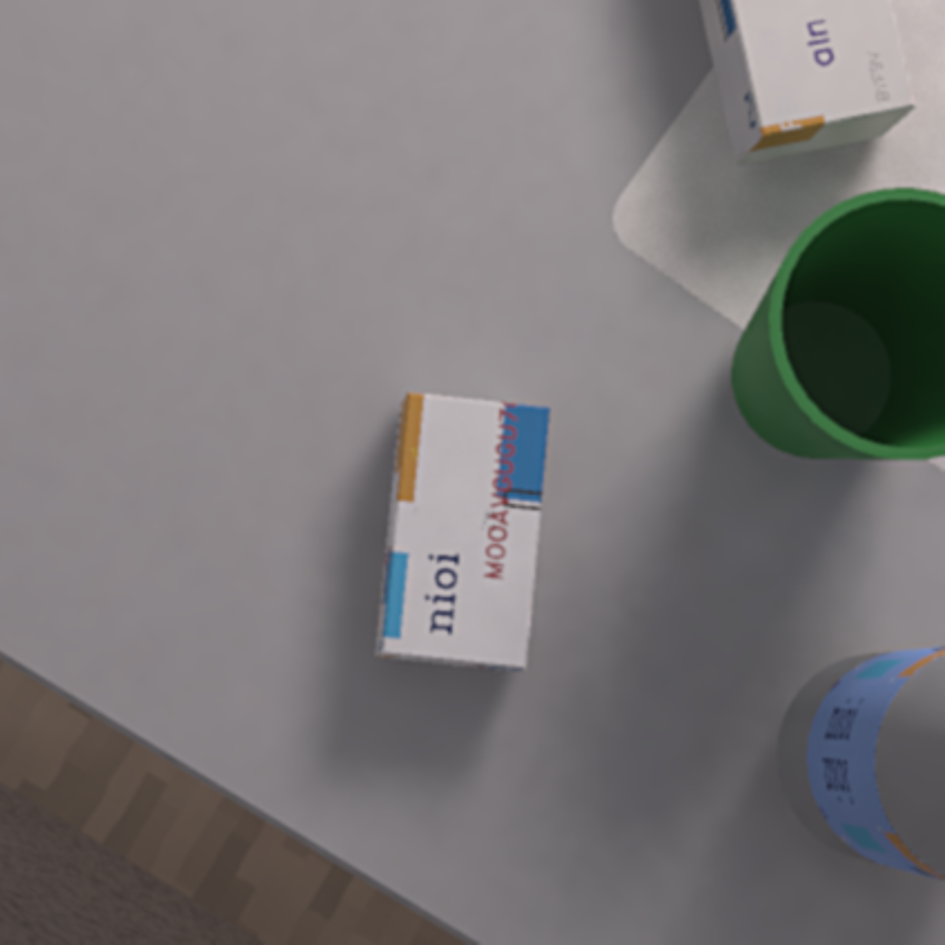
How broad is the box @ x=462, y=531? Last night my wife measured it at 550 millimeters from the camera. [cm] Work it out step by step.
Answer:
Depth = 55.0 cm (your figure)
Opposite edges: (388, 524), (537, 539)
Apparent size = sqrt((537 - 388)**2 + (539 - 524)**2) = 150 px
Focal length ~ 2580 px
Real size = depth * apparent size / focal length = 55.0 * 150 / 2580 = 3.2 cm
